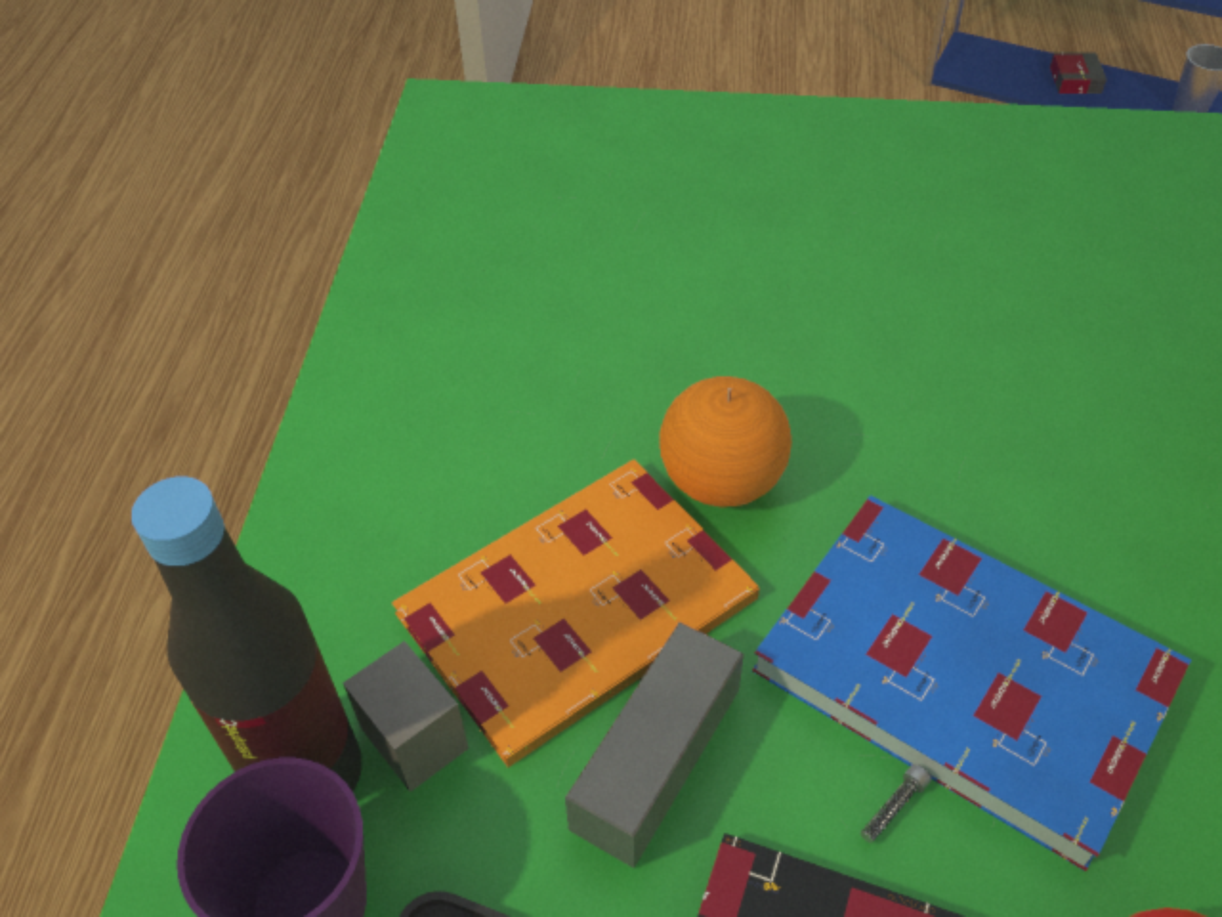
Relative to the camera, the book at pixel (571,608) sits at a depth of 67.6 cm.
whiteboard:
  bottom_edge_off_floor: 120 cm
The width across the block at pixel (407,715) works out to 4.5 cm.
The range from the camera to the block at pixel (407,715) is 59.4 cm.
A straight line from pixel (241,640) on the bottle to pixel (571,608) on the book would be 22.5 cm long.
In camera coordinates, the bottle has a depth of 49.3 cm.
